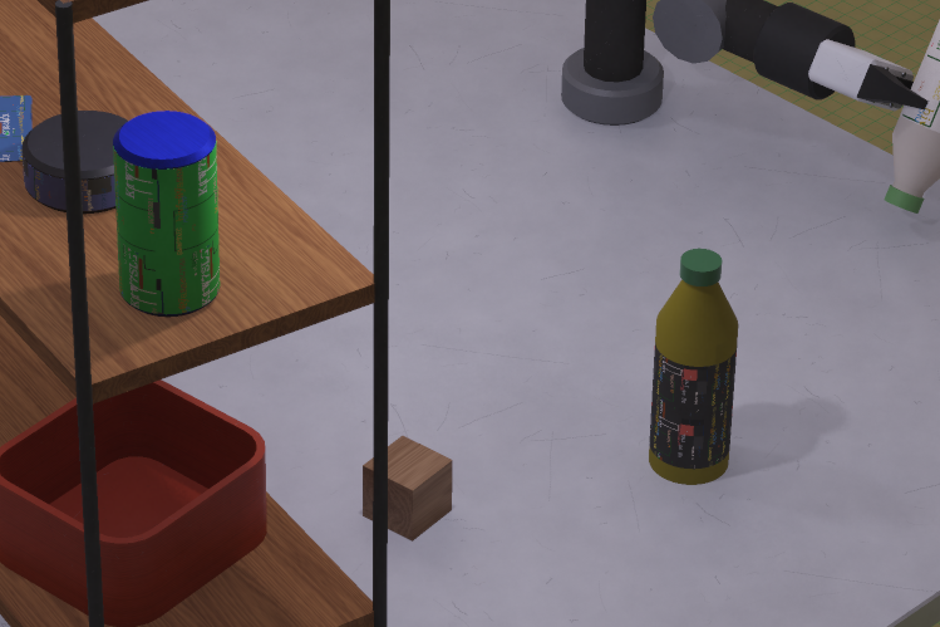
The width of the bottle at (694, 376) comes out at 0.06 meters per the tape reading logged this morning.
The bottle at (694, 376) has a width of 0.06 meters.
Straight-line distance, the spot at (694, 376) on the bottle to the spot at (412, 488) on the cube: 0.23 meters.
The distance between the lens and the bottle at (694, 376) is 2.64 meters.
